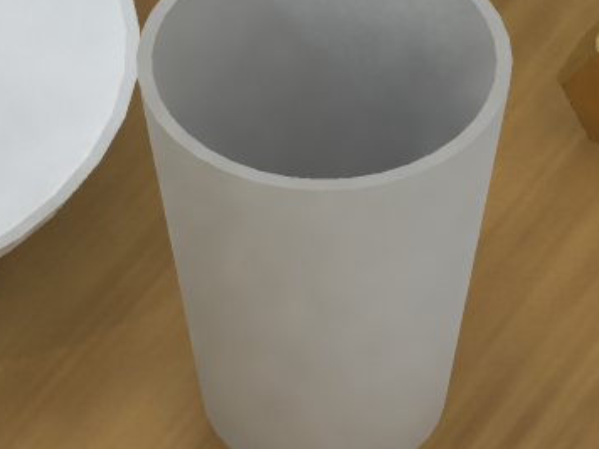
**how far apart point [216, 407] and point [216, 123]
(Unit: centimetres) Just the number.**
6

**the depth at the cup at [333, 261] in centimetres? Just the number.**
83

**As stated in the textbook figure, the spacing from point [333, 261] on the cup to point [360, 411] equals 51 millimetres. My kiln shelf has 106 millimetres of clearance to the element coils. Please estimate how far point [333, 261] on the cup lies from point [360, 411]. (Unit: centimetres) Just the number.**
5.1

